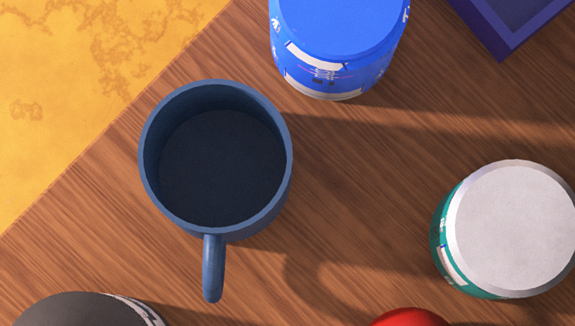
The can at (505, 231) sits 85.6 centimetres from the camera.
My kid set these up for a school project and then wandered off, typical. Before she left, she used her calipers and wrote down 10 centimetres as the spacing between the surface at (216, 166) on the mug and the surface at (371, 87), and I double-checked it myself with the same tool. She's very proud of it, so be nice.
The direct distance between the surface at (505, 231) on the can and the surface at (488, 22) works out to 13 centimetres.
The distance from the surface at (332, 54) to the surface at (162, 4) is 90.4 centimetres.
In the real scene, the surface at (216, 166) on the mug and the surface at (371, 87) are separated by 10 centimetres, point to point.
